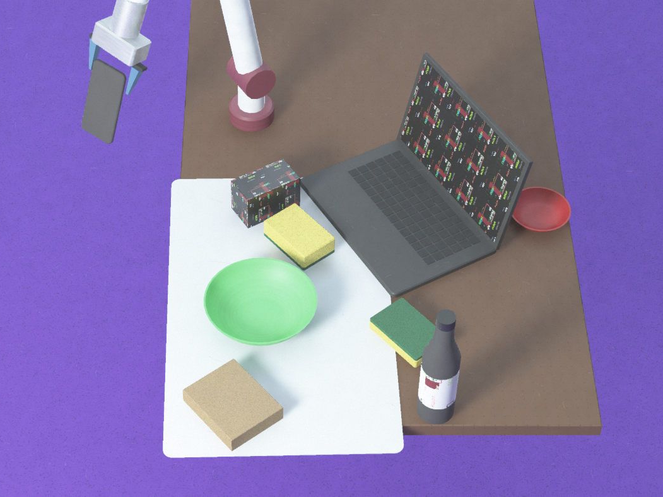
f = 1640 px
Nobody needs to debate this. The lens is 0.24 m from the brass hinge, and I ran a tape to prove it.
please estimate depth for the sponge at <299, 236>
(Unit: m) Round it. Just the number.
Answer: 2.8
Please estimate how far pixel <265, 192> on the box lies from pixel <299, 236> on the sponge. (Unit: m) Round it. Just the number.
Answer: 0.1
